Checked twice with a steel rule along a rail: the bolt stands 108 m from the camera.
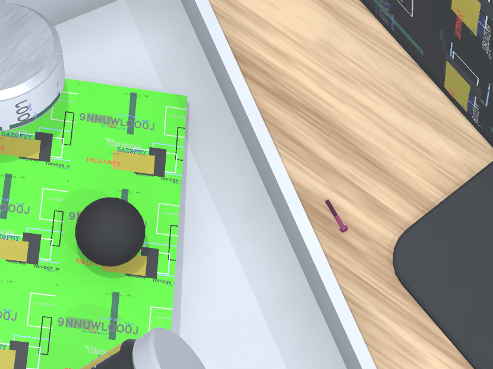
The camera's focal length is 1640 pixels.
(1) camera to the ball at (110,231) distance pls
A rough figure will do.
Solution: Around 99 cm
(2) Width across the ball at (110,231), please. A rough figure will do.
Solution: Around 4 cm
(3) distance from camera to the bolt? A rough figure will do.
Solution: Roughly 108 cm. The 108 m figure must have the wrong number or unit.
